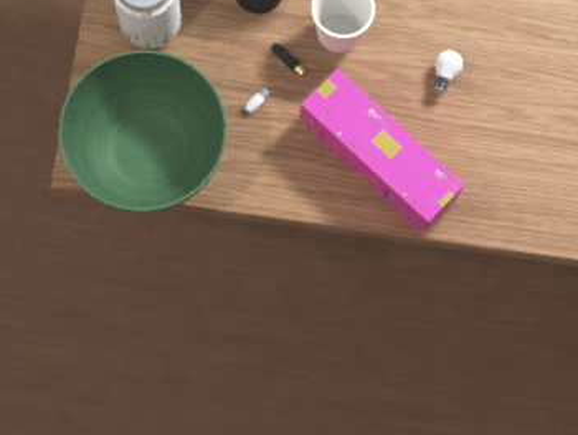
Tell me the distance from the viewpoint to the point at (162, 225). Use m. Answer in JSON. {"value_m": 2.23}
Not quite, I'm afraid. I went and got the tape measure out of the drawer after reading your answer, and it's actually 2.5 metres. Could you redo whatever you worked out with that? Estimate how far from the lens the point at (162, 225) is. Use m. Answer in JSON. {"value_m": 2.5}
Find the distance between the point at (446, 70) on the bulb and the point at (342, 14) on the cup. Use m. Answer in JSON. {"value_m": 0.17}
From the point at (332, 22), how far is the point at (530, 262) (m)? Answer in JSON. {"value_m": 0.84}
